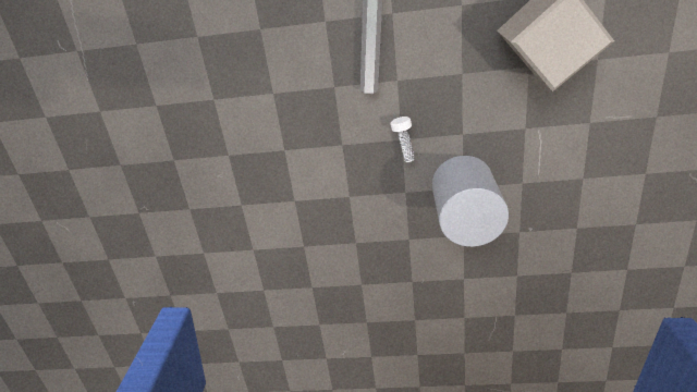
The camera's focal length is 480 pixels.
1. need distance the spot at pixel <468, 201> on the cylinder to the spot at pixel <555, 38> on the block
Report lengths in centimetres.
7.2 cm
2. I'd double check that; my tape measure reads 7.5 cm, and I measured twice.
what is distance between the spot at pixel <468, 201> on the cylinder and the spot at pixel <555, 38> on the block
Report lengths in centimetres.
7.5 cm
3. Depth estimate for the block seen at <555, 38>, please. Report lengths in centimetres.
18.7 cm
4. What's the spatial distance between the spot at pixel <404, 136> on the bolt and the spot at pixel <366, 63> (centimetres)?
4 cm
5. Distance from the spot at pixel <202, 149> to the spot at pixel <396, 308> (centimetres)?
14.9 cm
